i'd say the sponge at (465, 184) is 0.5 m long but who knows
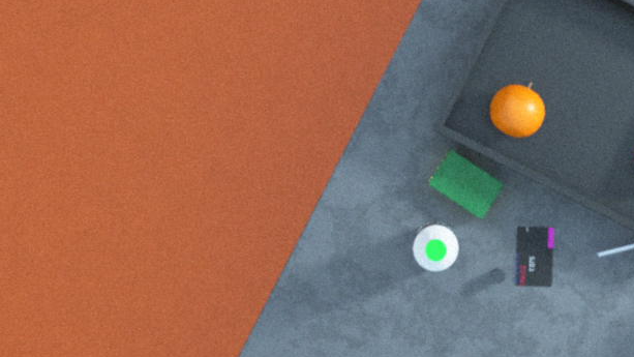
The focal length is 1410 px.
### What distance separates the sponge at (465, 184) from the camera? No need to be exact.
~2 m.

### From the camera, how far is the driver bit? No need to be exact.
~2.1 m.

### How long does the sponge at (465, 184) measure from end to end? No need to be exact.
~0.1 m.

